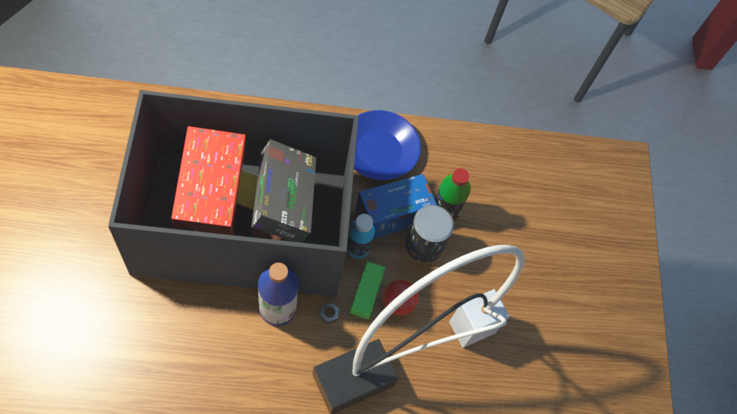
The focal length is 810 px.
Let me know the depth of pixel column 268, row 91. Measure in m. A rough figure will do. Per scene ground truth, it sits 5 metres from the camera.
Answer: 5 metres
